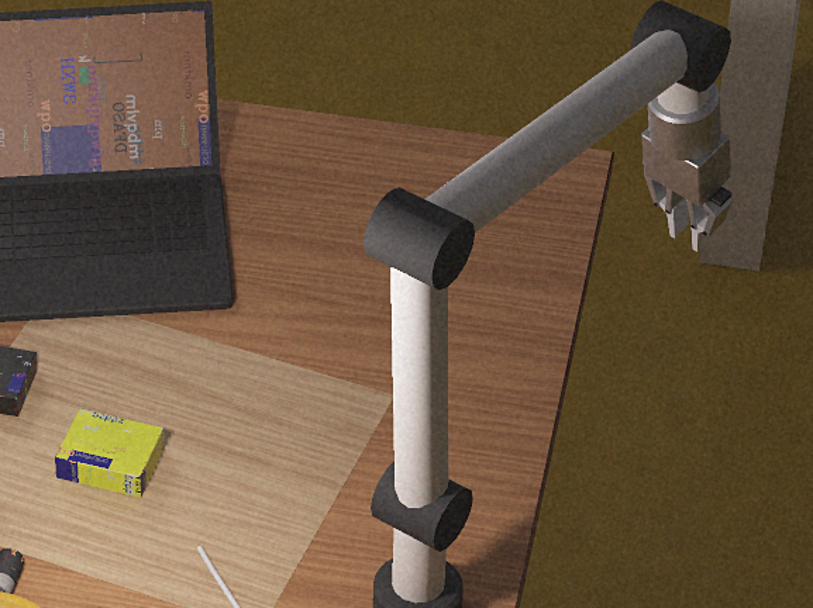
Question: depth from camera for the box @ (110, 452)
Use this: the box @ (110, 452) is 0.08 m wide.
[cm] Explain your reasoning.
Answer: Physical size = 8.0 cm, as given
Edge pixels: (63, 442), (155, 463)
Apparent size = √((155 - 63)² + (463 - 442)²) = 94 px
Focal length ≈ 3390 px
Depth = focal length × physical size / apparent size = 3390 × 8.0 / 94 = 288.5 cm
